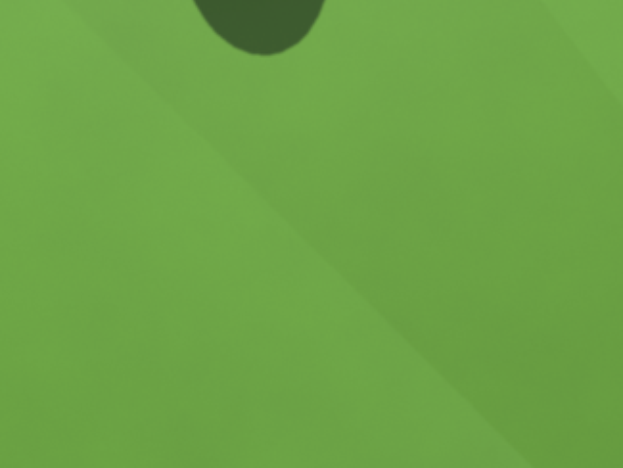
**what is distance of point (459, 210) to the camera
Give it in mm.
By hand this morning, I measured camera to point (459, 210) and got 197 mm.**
197 mm

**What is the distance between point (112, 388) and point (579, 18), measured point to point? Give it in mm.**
138 mm

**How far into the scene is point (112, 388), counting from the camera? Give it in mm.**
210 mm

